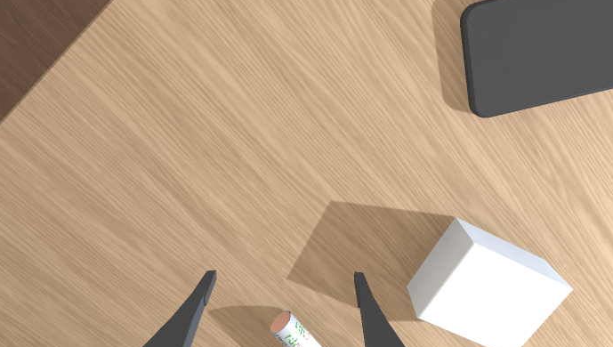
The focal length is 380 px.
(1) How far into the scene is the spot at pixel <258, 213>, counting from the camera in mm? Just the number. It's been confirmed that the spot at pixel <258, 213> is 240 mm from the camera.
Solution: 240
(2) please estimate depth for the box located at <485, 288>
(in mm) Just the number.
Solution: 218
